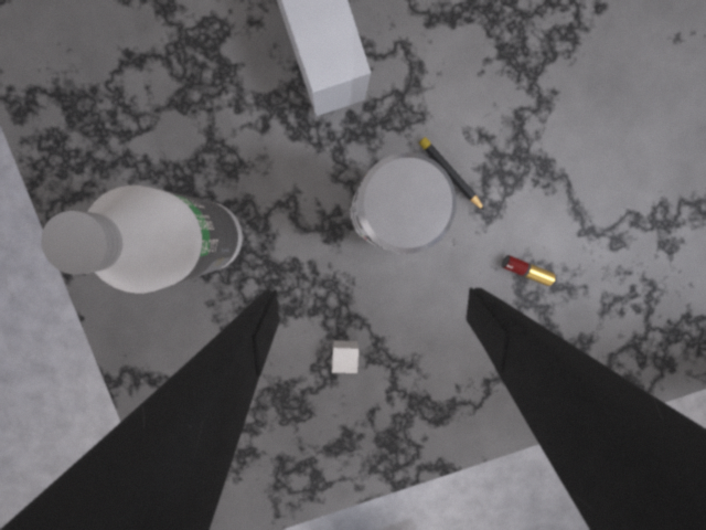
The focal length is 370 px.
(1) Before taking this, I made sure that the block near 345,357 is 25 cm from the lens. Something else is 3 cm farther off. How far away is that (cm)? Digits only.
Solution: 28
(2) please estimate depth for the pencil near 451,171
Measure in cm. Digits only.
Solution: 25.3
